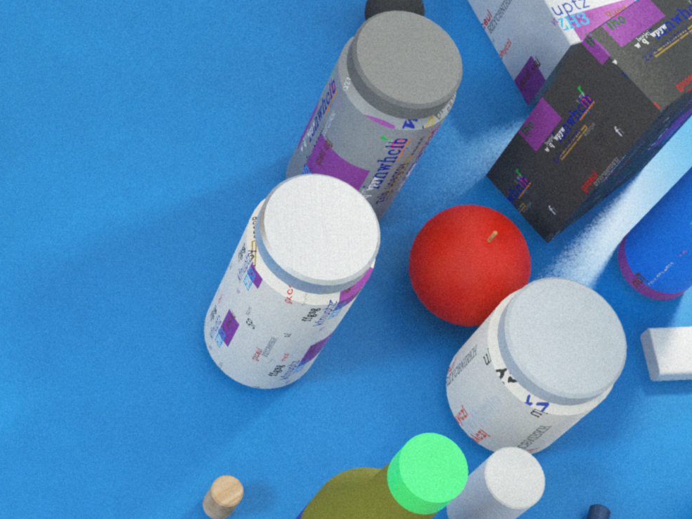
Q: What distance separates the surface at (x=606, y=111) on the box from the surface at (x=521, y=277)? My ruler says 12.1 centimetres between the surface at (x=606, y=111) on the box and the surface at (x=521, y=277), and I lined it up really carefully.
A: 12.1 centimetres.
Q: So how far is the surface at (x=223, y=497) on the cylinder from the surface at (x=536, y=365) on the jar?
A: About 20.4 centimetres.
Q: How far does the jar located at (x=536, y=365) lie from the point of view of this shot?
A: About 88.5 centimetres.
